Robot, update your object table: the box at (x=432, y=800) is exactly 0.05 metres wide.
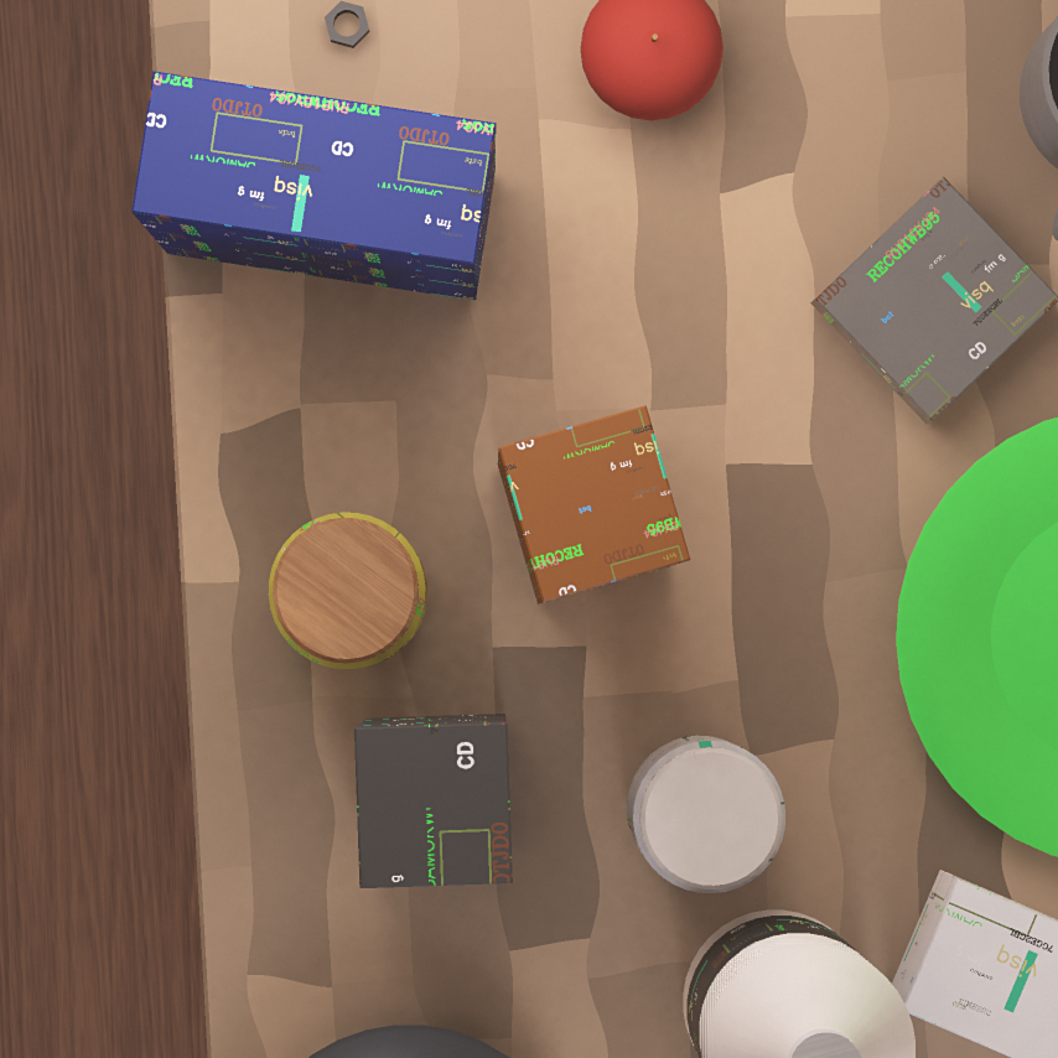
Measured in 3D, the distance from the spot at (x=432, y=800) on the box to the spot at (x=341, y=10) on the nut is 0.32 metres.
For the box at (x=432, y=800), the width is 0.05 metres.
